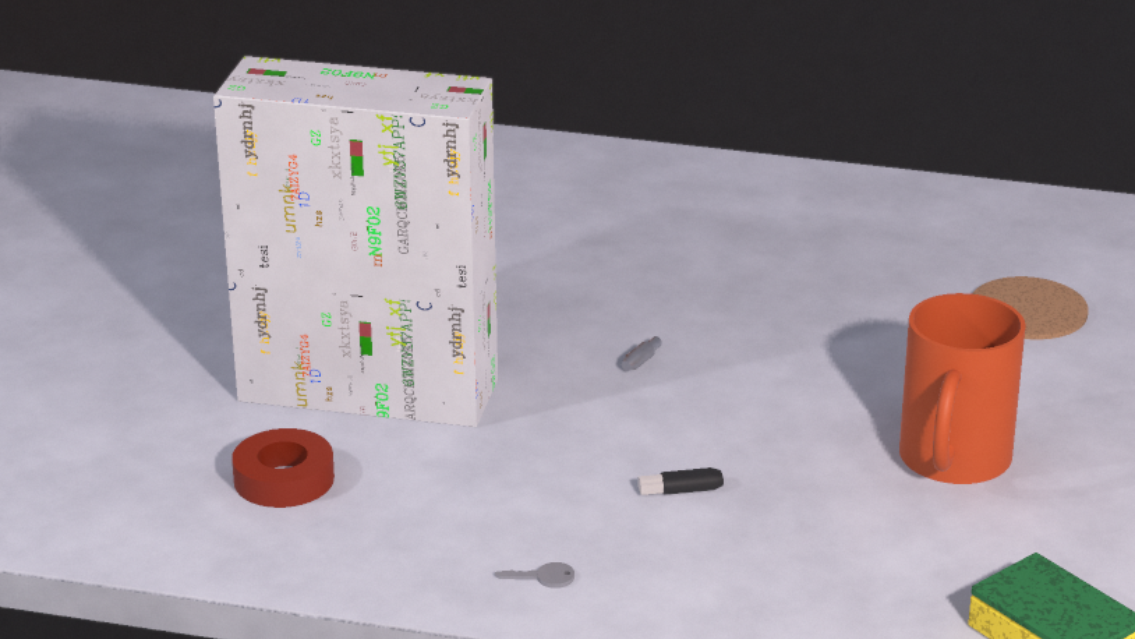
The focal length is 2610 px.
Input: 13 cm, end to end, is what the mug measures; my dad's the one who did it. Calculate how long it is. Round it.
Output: 13 cm.
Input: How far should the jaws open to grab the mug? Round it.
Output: About 8 cm.
